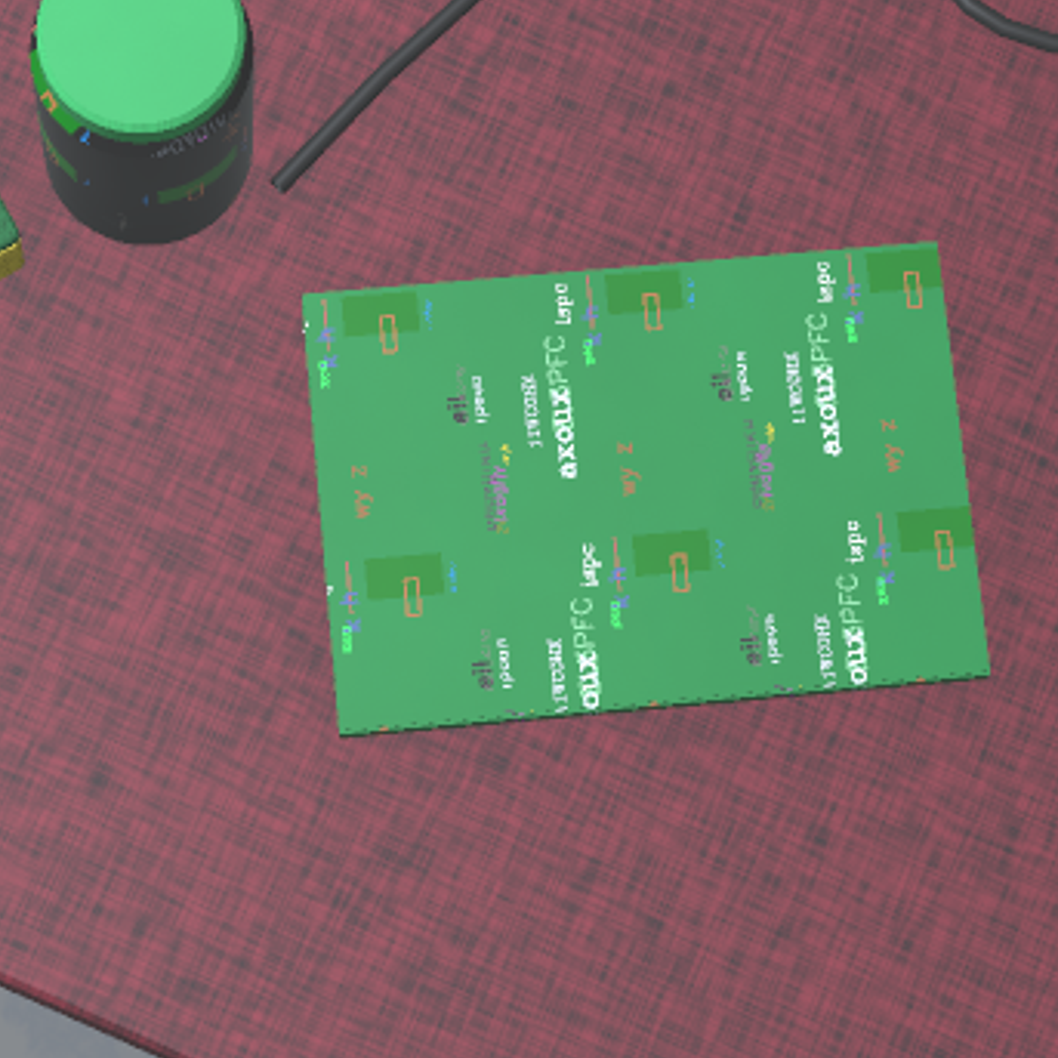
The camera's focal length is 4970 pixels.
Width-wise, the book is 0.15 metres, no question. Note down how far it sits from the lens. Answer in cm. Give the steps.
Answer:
True size = 15.0 cm (from the question)
Edge pixels: (624, 268), (664, 707)
Size in pixels = √((664 - 624)² + (707 - 268)²) = 441 px
Distance from the camera = focal length · true size / size in pixels = 4970 · 15.0 / 441 = 169.0 cm
